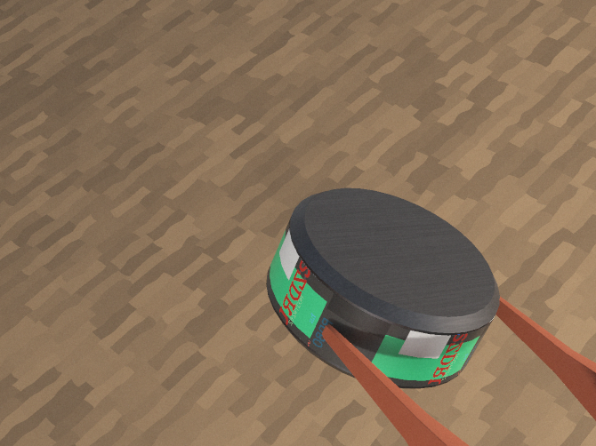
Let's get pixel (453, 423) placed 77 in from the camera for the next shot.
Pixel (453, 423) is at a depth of 69 in.
